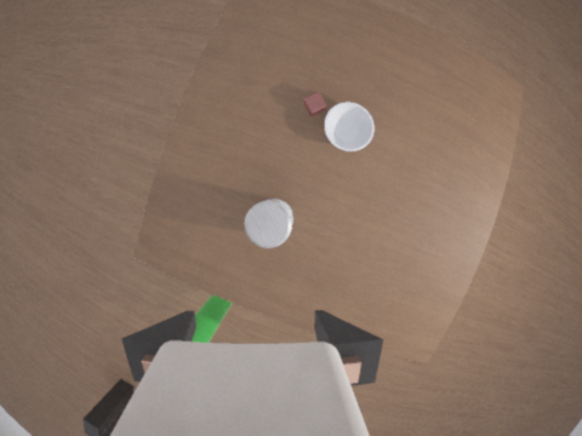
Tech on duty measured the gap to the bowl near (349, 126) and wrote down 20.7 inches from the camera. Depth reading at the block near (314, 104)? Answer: approximately 19.5 inches
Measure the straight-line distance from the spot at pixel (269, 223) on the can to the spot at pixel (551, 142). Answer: approximately 80.5 inches
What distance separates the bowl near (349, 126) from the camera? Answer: 20.7 inches
